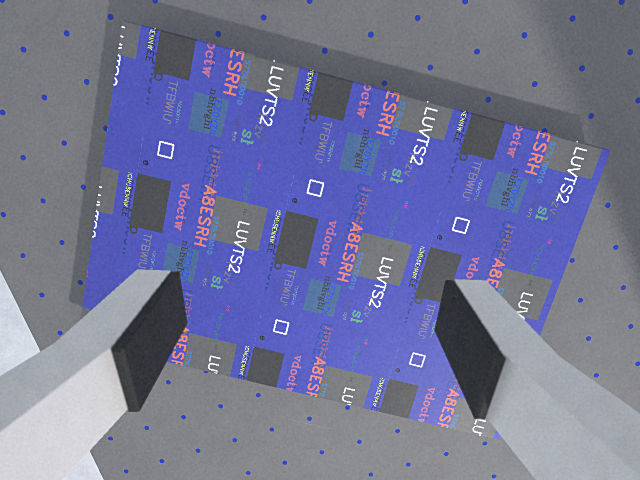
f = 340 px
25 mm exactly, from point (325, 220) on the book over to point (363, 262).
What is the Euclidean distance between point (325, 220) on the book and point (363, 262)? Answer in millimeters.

That's given as 25 mm.

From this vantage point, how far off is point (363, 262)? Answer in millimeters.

The camera is 152 mm from point (363, 262).

